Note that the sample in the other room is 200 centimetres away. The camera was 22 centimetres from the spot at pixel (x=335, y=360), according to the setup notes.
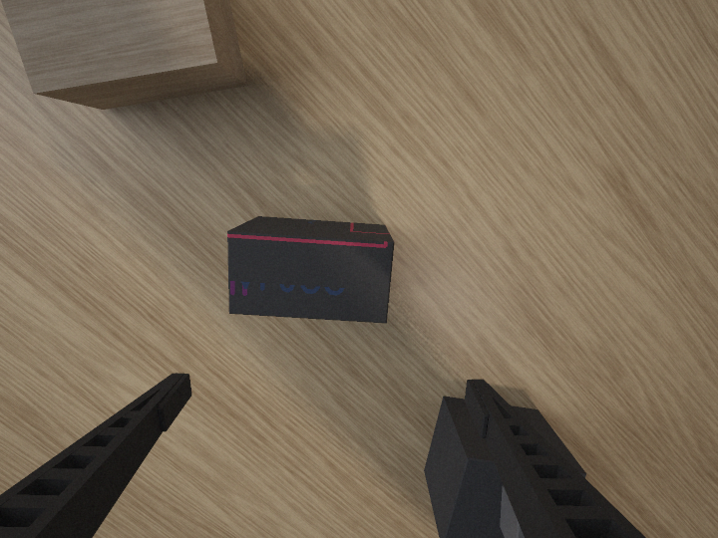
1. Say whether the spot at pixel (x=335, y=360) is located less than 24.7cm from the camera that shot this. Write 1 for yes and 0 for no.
1
